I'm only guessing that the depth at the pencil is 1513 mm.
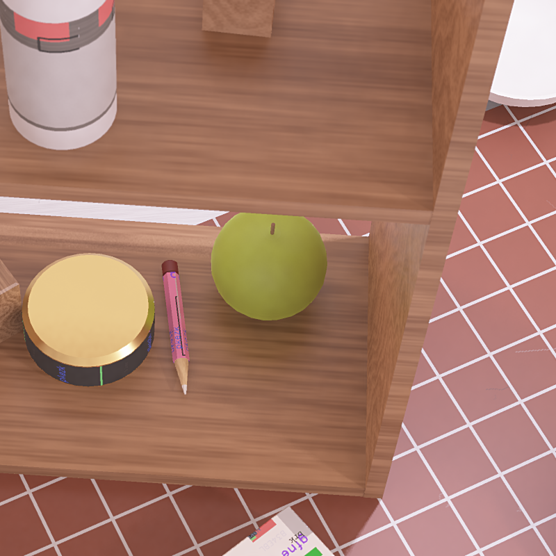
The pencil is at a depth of 1162 mm.
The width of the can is 84 mm.
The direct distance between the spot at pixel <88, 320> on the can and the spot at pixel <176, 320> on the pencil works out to 63 mm.
